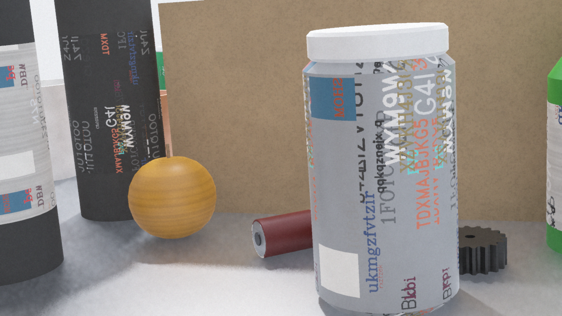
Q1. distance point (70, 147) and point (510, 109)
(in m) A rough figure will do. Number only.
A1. 0.45

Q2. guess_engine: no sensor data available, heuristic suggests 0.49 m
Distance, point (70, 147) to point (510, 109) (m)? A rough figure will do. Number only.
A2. 0.45

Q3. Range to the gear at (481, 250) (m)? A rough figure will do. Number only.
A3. 0.44

